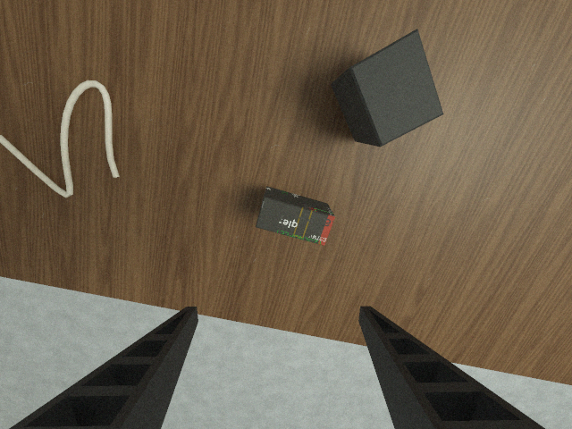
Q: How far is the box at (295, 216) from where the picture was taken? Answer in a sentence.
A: Measured from the camera, the box at (295, 216) is 212 mm away.
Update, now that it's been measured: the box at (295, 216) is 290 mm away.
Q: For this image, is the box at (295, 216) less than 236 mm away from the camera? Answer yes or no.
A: No
